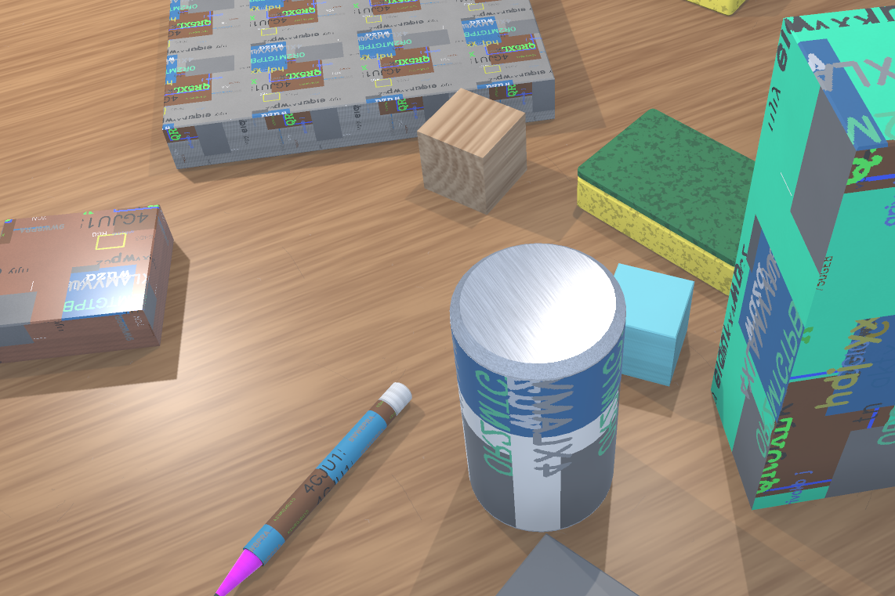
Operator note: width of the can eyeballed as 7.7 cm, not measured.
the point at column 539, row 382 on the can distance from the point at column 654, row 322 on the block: 12.9 cm
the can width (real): 6.2 cm
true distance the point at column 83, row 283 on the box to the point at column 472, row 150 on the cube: 20.7 cm
